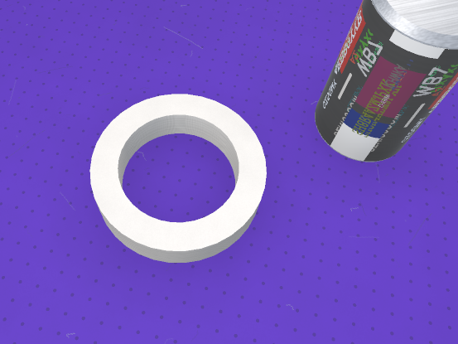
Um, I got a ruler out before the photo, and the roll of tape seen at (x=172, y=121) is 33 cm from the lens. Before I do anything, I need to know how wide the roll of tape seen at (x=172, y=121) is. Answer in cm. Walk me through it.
Distance ≈ 33.0 cm (your figure)
Opposite edges: (95, 146), (257, 207)
Span in pixels = sqrt((257 - 95)^2 + (207 - 146)^2) = 173 px
Focal length ≈ 460 px
Physical span = distance * span in pixels / focal length = 33.0 * 173 / 460 = 12.4 cm
